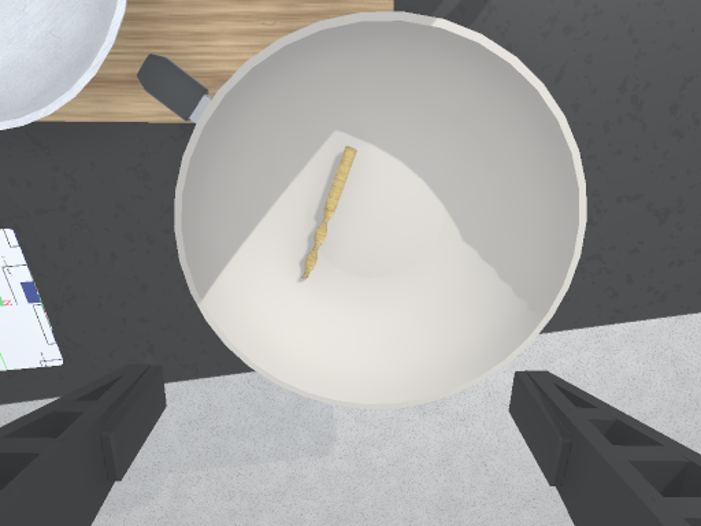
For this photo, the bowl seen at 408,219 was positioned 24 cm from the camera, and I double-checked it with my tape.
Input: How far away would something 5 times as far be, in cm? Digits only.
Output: 120
